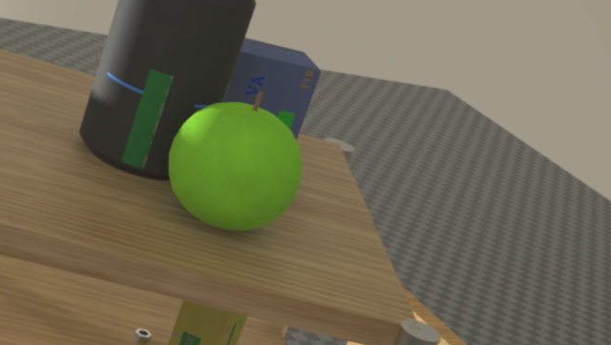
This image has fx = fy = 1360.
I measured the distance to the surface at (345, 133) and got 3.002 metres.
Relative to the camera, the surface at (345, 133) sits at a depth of 3.002 metres.
